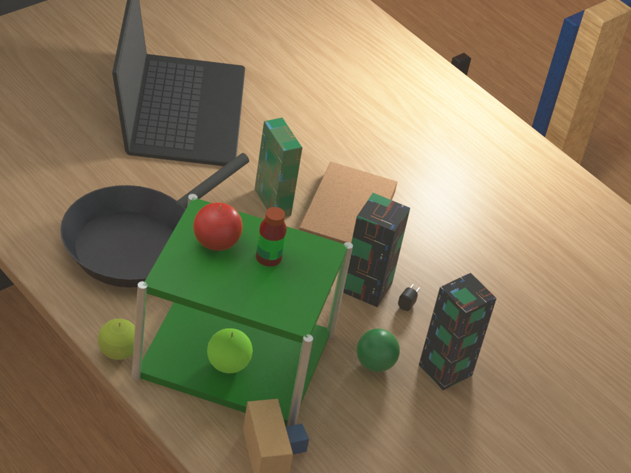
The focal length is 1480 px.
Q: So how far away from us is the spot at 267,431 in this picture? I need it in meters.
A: About 2.31 m from the camera.
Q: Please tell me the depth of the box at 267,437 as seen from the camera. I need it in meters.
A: It's roughly 2.3 m from the lens.
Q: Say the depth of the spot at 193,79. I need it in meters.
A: Around 3.02 m.
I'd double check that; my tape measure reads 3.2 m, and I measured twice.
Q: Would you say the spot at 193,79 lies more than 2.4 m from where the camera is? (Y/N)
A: Y
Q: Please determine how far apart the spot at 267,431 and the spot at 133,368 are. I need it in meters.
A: I get 0.28 m.
